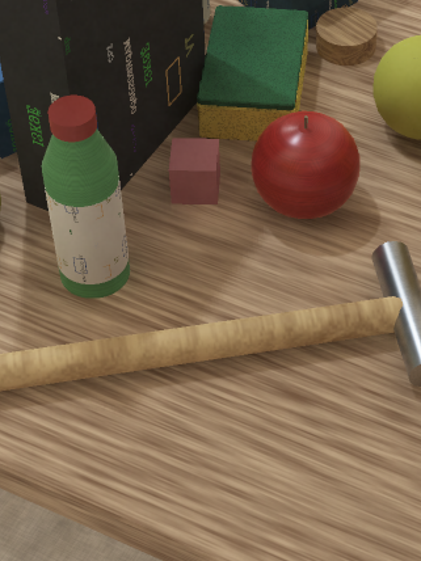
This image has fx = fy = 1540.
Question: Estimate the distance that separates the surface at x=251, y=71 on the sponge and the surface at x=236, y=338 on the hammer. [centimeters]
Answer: 25.1

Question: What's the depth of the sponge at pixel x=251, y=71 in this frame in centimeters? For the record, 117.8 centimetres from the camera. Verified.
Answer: 117.8

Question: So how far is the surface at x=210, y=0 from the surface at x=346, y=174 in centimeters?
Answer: 28.6

